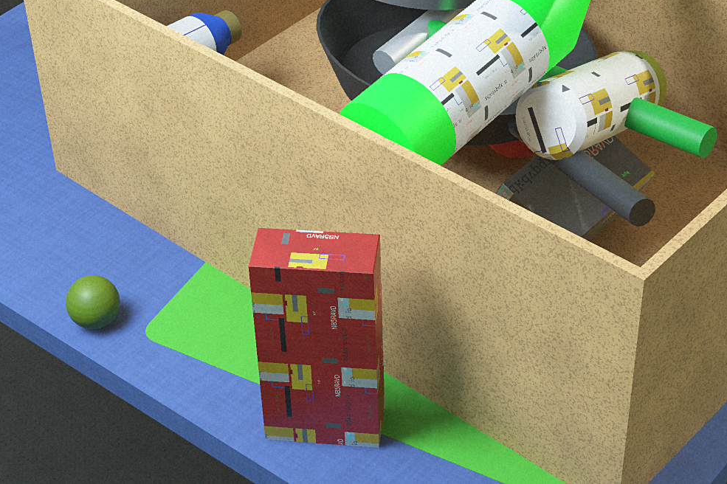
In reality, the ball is 4.1 cm wide.
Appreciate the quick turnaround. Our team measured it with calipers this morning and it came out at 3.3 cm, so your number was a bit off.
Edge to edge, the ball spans 3.3 cm.
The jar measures 4.7 cm across.
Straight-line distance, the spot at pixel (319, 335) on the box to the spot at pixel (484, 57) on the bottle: 18.5 cm.
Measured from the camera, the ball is 99 cm away.
